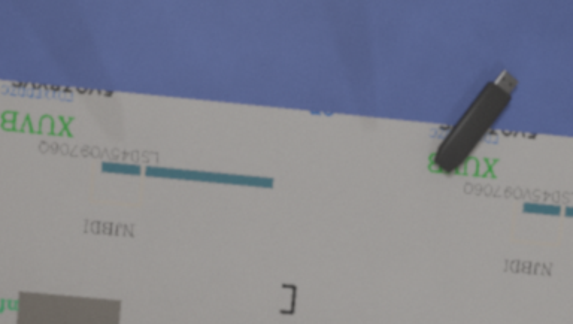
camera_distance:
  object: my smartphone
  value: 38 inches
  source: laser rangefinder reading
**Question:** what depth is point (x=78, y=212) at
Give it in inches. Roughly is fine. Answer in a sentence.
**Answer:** Point (x=78, y=212) sits 9 inches from the camera.

